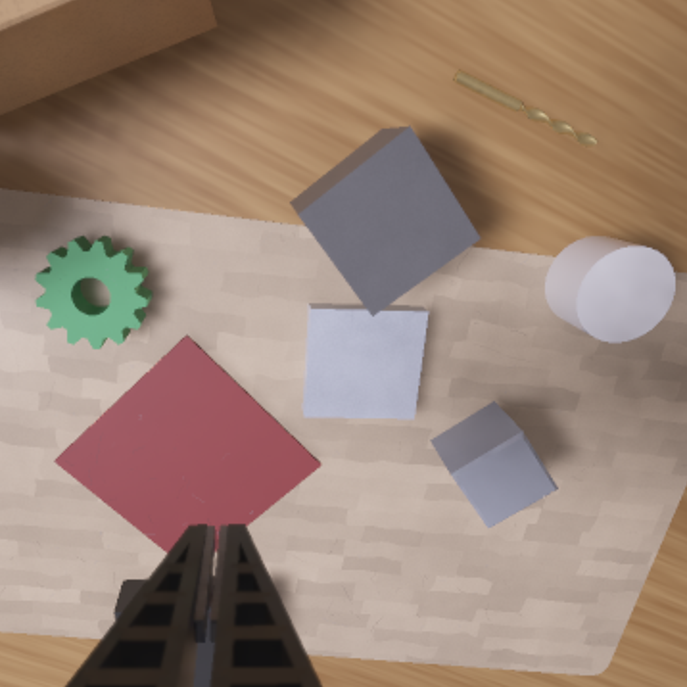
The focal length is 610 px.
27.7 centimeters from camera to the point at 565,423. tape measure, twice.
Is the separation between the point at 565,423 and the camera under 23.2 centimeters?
no
